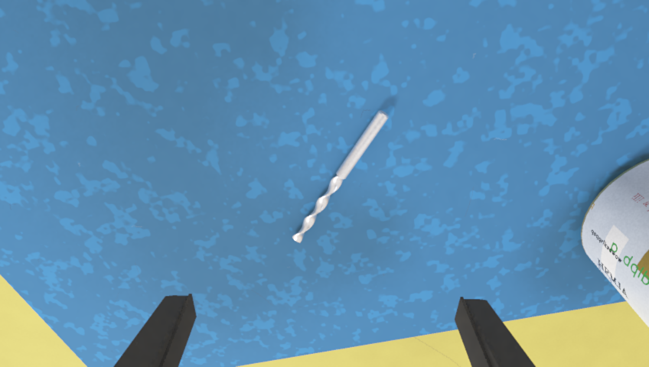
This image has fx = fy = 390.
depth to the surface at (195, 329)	22 centimeters
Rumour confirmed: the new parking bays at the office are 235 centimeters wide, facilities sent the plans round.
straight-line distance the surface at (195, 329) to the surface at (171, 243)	6.3 centimeters
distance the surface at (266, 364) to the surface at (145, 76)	18 centimeters
